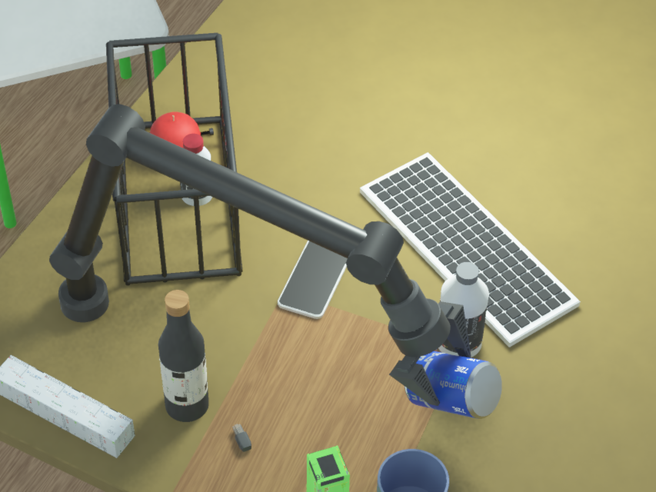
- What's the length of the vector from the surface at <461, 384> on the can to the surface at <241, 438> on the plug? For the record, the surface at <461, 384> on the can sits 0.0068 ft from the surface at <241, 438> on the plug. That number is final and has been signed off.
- 0.0068 ft can't be right. It looks like about 1 ft.
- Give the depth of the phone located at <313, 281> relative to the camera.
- 7.7 ft
